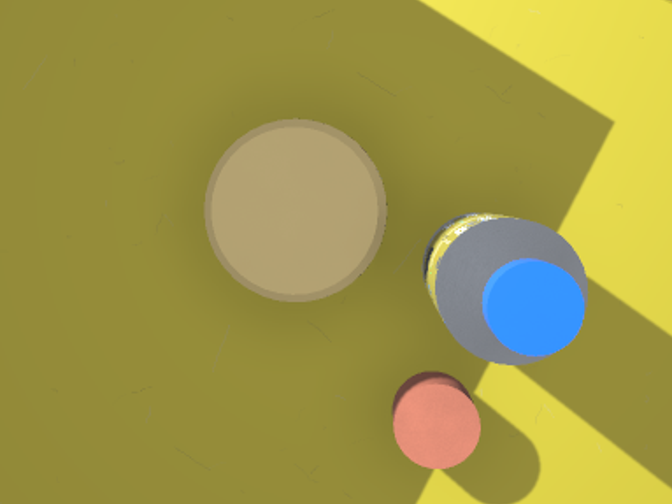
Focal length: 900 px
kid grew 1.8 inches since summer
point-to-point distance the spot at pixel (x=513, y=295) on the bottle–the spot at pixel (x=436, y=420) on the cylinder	5.8 inches.
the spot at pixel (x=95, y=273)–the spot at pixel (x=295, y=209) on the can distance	4.6 inches.
